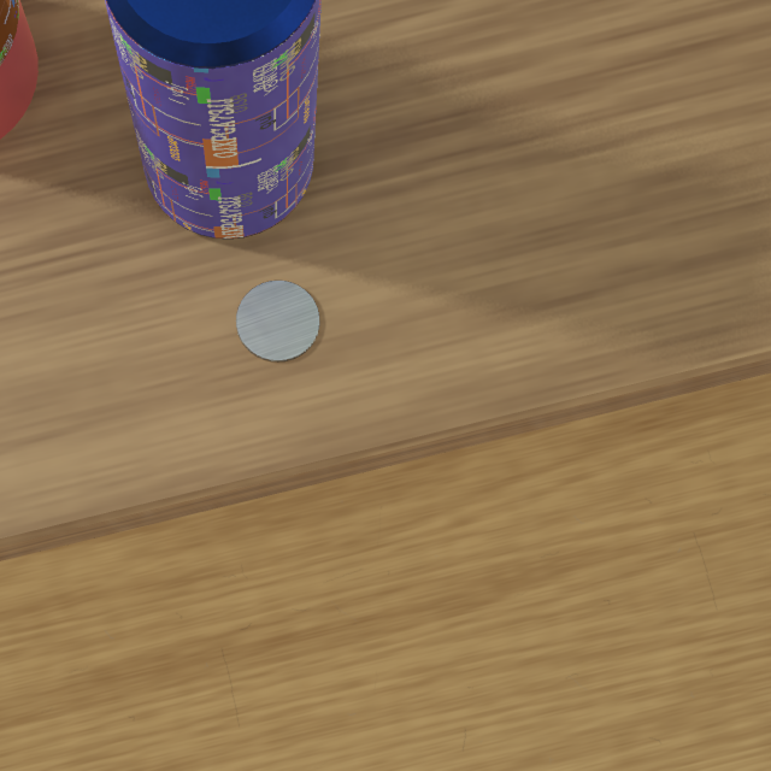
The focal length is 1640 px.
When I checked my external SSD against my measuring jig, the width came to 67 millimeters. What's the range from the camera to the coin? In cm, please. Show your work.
Real size ≈ 2.5 cm
Endpoints: (236, 321), (319, 321)
Apparent size = 319 - 236 = 83 px
Depth = focal length · real size / apparent size = 1640 · 2.5 / 83 = 49.4 cm
